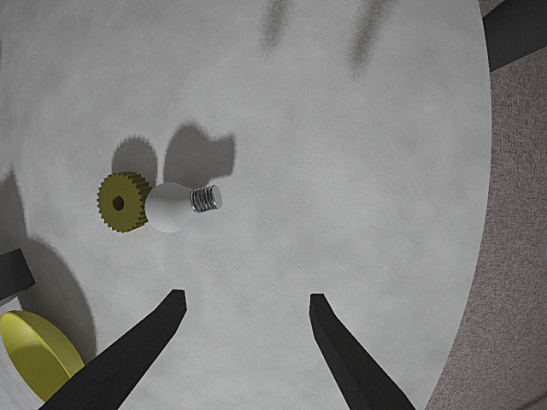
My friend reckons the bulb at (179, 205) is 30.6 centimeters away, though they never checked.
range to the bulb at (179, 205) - 17.9 centimeters
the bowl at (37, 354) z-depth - 26.2 centimeters
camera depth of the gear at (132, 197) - 19.6 centimeters
